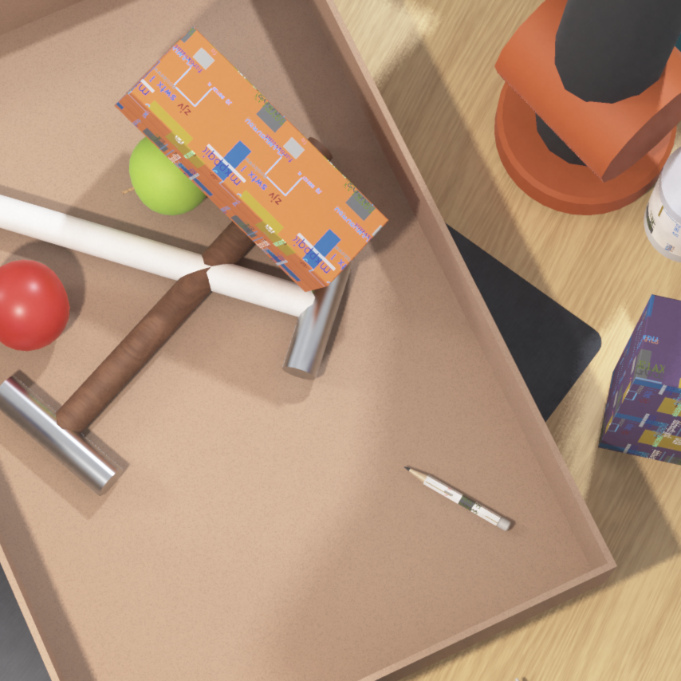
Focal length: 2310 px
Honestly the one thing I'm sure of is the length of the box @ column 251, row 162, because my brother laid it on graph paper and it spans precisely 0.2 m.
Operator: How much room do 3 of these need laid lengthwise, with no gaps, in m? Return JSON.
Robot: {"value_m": 0.6}
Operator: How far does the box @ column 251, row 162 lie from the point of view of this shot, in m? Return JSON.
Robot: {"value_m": 1.67}
